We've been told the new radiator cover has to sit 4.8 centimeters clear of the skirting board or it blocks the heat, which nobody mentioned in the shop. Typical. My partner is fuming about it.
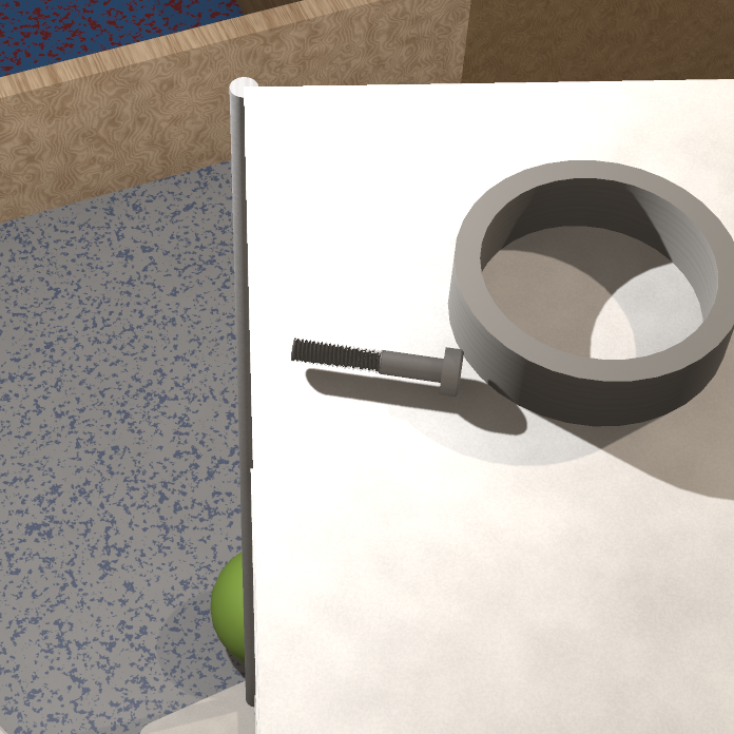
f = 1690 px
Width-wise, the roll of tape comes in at 9 centimeters.
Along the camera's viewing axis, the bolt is 53.3 centimeters out.
